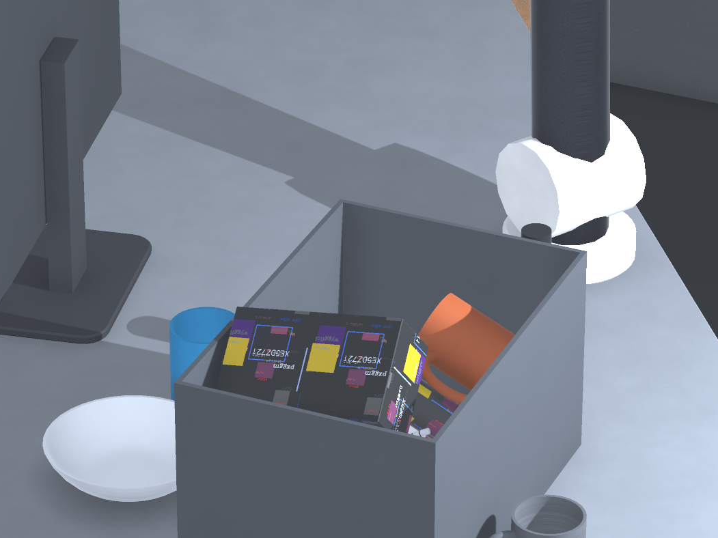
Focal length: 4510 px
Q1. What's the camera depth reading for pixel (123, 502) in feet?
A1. 14.3 ft

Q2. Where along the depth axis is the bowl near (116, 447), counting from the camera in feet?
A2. 14.6 ft

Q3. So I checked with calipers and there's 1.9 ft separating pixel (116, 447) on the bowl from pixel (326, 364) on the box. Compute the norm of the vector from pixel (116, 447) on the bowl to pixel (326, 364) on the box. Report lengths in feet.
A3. 1.9 ft

